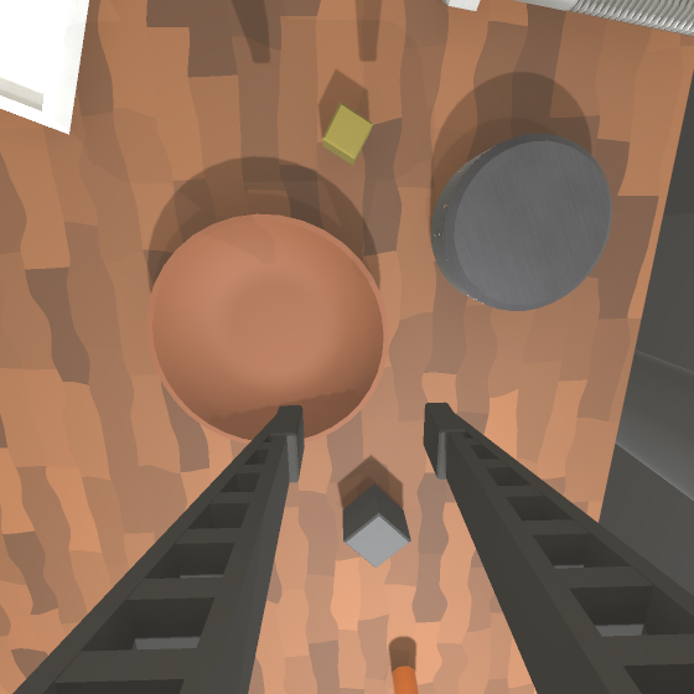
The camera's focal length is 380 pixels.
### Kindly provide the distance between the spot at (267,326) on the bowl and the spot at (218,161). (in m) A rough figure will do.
Approximately 0.09 metres.

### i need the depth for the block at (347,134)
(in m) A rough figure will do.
Approximately 0.19 metres.

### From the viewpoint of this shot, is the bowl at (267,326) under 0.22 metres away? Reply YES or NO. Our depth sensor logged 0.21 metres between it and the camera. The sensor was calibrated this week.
YES.

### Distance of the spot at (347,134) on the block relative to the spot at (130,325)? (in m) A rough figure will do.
Approximately 0.15 metres.

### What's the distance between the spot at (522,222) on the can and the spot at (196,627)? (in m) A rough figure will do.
Approximately 0.18 metres.

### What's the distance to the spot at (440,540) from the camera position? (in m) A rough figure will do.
Approximately 0.26 metres.

